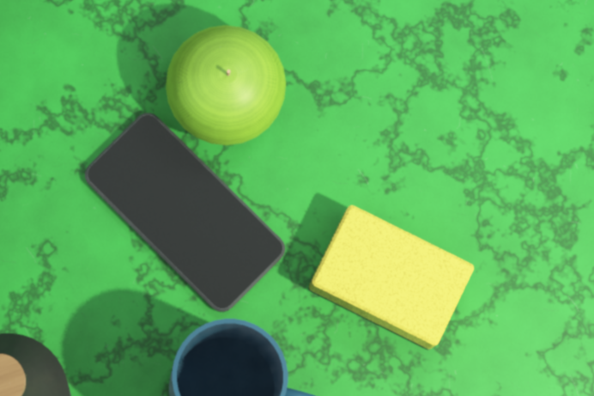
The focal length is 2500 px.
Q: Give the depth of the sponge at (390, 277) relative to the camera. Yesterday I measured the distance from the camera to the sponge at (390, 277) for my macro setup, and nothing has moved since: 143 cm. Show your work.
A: Depth = 143.0 cm (as stated)
There's nothing to calculate: the depth is 143.0 cm.
